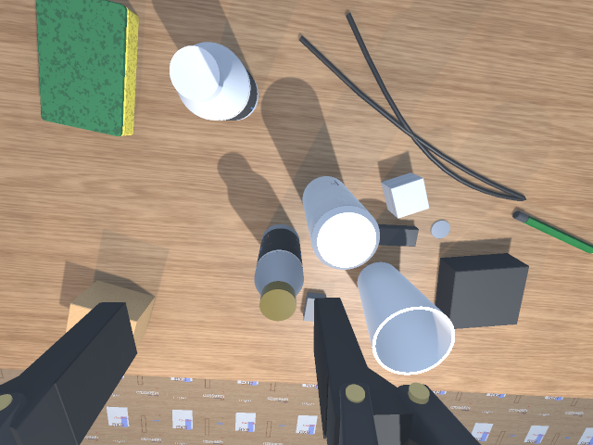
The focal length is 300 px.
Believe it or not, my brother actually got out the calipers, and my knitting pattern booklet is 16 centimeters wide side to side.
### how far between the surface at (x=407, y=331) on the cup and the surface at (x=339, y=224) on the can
19.2 centimeters

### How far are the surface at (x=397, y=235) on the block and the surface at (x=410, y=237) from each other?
1.5 centimeters

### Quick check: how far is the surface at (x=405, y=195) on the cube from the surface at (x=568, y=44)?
22.7 centimeters

